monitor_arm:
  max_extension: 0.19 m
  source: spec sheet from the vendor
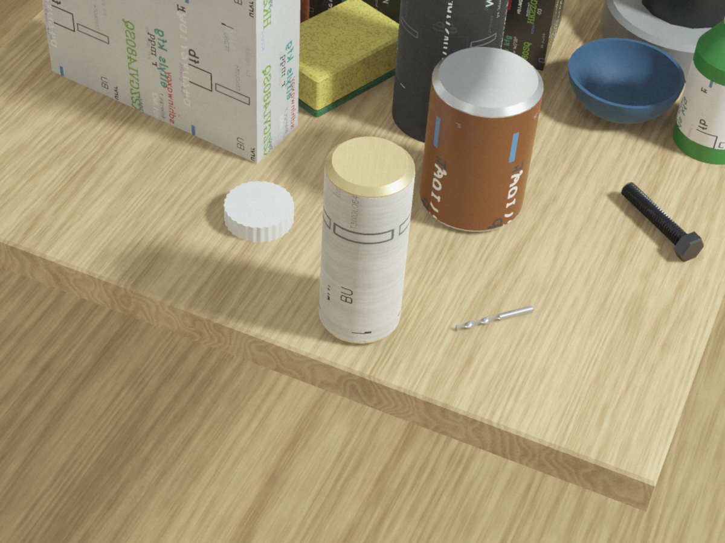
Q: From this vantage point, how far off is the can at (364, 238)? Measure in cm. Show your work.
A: Physical size ≈ 5.2 cm
Opposite edges: (321, 238), (407, 241)
Size in the image = √((407 - 321)² + (241 - 238)²) = 86 px
Focal length ≈ 1360 px
Distance from the camera = focal length · physical size / size in the image = 1360 · 5.2 / 86 = 82.2 cm
